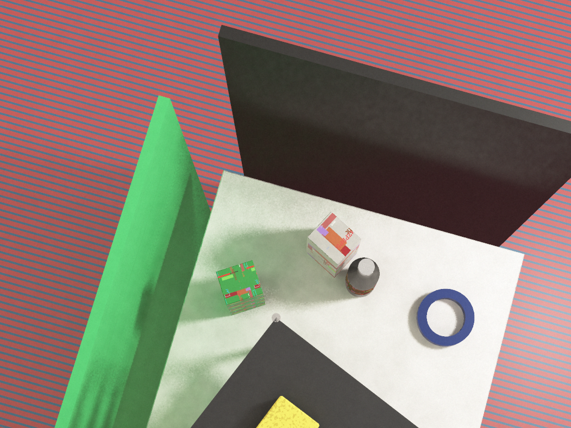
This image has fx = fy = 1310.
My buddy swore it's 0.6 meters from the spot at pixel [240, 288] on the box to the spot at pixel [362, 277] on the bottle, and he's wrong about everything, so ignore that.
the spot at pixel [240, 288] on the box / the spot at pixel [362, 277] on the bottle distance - 0.22 meters
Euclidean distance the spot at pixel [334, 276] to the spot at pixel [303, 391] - 0.61 meters
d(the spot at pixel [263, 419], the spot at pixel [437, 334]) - 0.67 meters
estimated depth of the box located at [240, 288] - 2.39 meters
